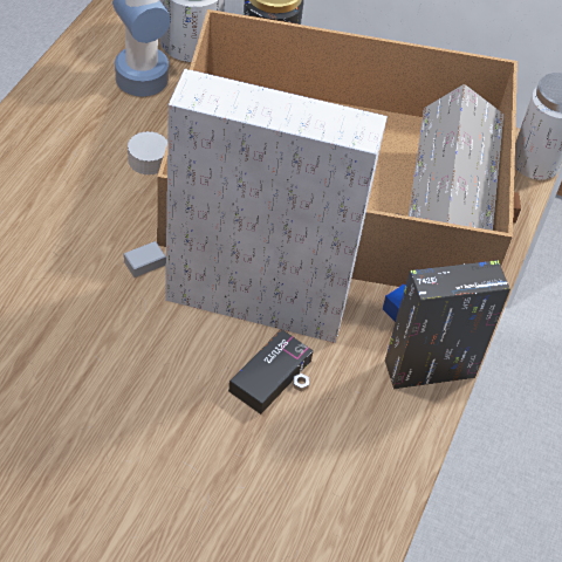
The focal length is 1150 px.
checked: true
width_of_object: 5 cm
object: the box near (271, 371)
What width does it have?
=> 5 cm.
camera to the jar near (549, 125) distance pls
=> Roughly 147 cm.
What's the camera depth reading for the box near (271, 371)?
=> Roughly 129 cm.
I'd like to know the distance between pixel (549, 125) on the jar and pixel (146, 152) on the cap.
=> Roughly 52 cm.
